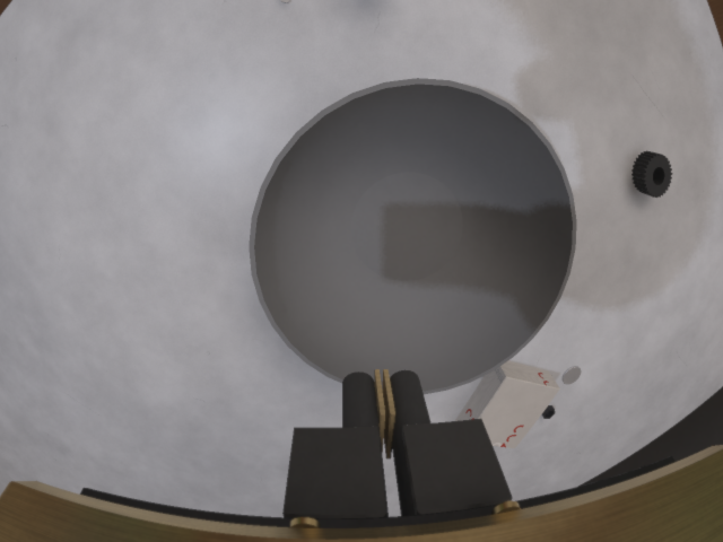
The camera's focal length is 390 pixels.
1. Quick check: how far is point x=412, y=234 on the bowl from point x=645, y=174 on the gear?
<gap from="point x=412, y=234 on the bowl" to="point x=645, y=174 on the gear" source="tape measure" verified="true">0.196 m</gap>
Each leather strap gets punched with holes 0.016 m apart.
0.196 m
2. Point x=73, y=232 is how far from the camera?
about 0.251 m
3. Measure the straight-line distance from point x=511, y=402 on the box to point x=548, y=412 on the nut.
about 0.087 m
